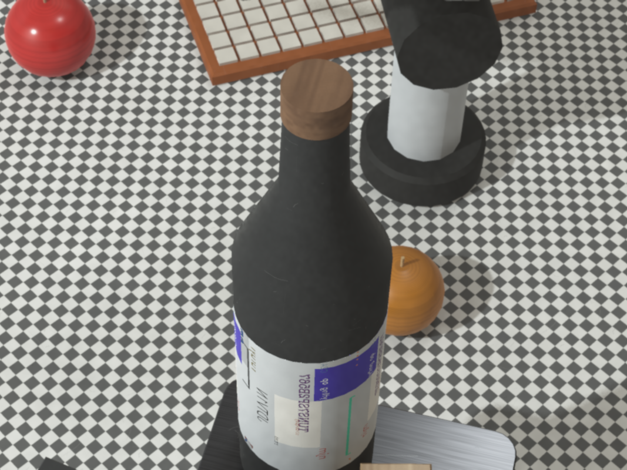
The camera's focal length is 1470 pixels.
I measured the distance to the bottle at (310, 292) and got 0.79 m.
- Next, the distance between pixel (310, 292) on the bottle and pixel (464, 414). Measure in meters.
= 0.516
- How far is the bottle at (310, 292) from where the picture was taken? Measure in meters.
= 0.79
